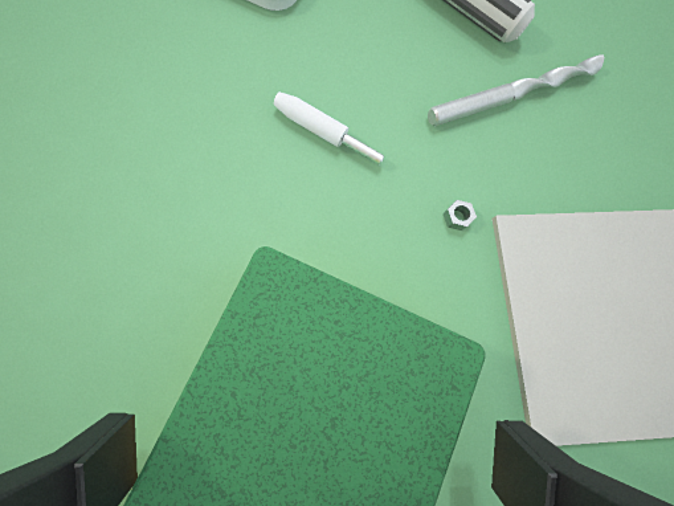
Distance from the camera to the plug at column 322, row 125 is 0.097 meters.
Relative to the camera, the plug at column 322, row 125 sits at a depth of 0.097 meters.
